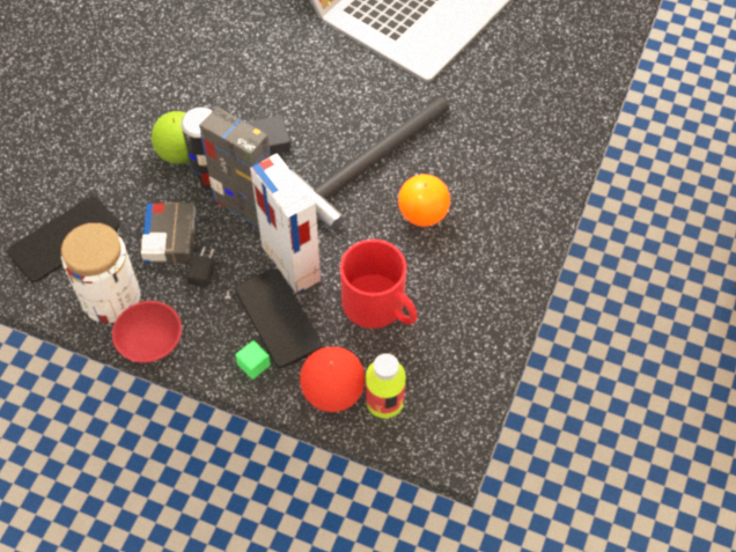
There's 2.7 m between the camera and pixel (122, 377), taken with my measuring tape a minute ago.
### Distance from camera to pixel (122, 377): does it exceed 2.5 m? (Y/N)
Y.

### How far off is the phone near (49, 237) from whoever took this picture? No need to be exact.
The depth is 1.9 m.

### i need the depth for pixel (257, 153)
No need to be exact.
It's 1.7 m away.

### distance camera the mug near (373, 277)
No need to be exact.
Depth: 1.8 m.

